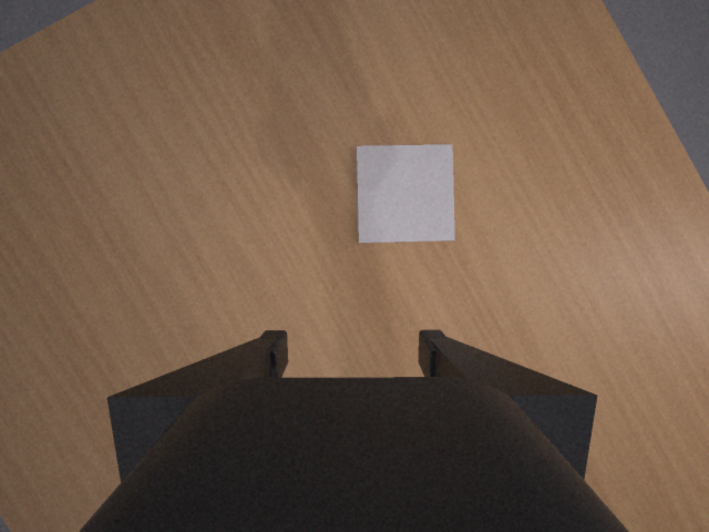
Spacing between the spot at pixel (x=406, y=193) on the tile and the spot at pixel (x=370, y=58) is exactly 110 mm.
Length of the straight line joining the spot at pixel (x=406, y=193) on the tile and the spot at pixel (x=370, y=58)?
110 mm

